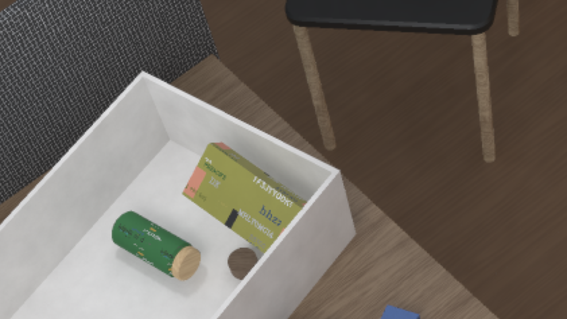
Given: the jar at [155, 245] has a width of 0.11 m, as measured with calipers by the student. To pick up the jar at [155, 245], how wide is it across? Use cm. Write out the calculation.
Real span ~ 11.0 cm (as stated)
No estimate is needed, so the answer is 11.0 cm.
